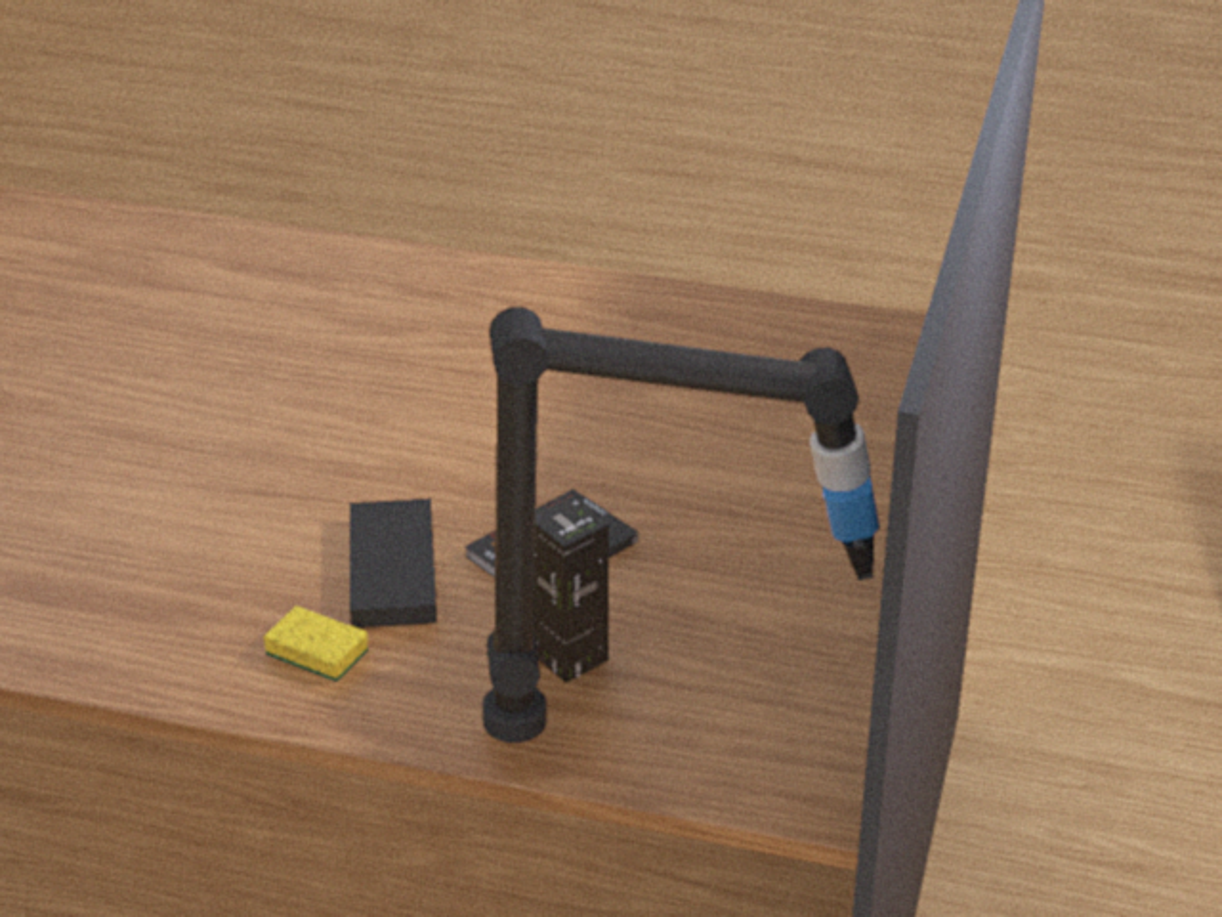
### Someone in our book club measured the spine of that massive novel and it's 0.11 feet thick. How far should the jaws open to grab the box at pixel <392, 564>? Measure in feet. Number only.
0.3

